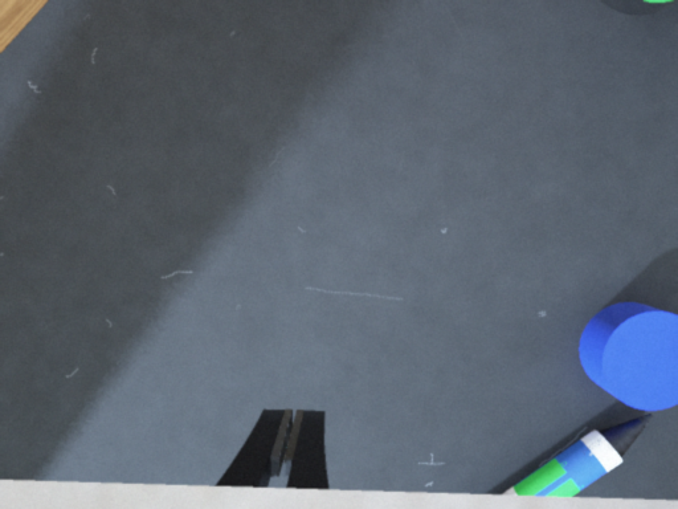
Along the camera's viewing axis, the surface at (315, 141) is 243 millimetres out.
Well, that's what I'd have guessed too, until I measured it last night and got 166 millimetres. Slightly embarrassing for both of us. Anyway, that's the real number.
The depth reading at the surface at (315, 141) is 166 millimetres.
